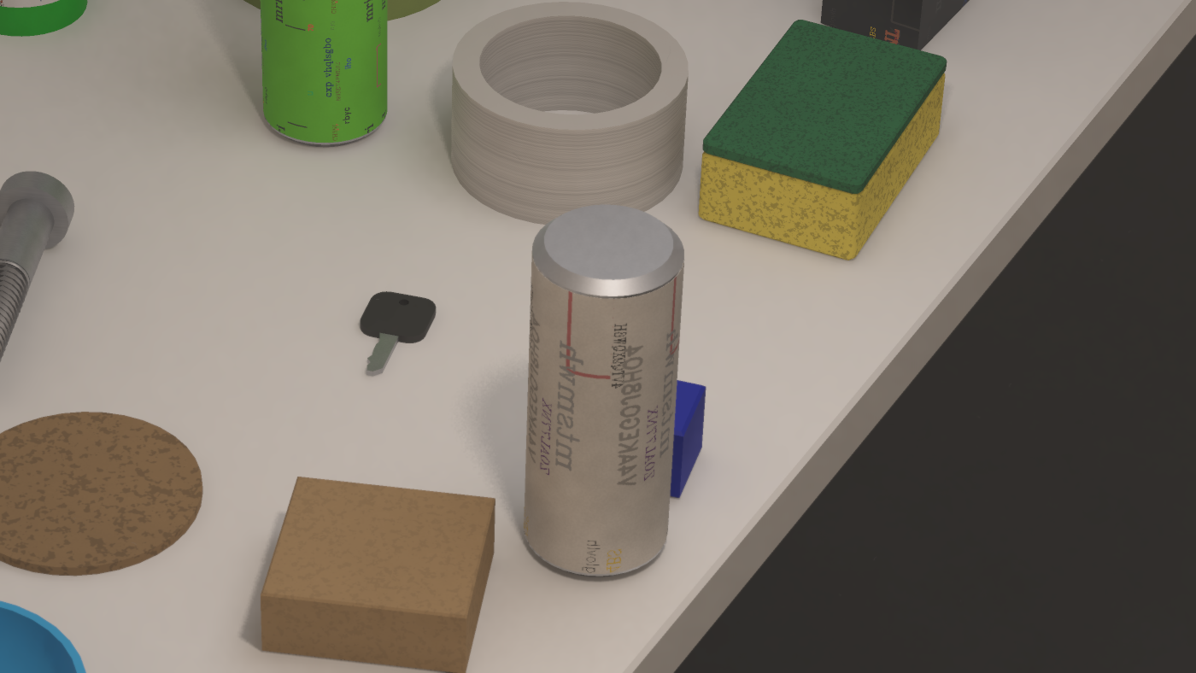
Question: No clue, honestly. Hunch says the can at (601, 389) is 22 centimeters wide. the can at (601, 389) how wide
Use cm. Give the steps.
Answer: Depth ≈ 126.5 cm
Edges: (528, 388), (676, 393)
Span in pixels = √((676 - 528)² + (393 - 388)²) = 148 px
Focal length ≈ 3580 px
Actual span = depth × span in pixels / focal length = 126.5 × 148 / 3580 = 5.2 cm
